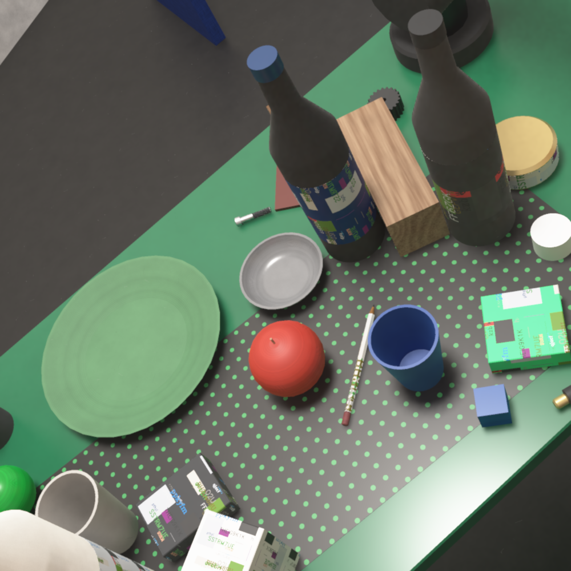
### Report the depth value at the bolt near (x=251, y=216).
Roughly 106.4 cm.

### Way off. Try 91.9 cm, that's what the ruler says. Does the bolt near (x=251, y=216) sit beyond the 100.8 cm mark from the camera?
No

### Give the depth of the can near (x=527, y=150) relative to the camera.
The camera is 80.6 cm from the can near (x=527, y=150).

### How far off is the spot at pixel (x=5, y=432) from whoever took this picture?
The depth is 88.7 cm.

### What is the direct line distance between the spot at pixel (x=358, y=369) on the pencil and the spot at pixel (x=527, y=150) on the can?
I get 26.8 cm.

